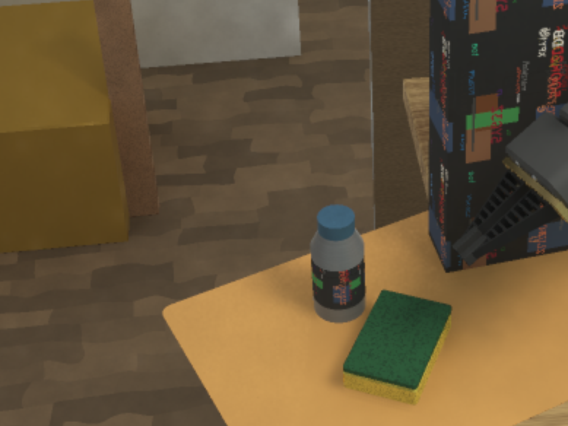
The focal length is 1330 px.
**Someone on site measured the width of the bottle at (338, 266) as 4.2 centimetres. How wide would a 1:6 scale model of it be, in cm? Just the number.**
0.7

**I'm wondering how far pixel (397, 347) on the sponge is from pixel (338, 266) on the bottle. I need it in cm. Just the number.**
8

